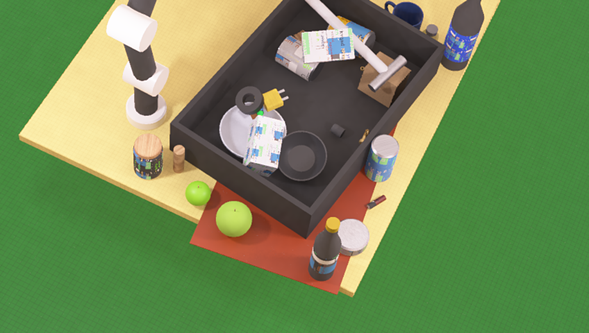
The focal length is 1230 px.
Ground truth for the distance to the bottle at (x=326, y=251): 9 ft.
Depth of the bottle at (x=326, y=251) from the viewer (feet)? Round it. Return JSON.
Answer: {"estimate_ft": 9}
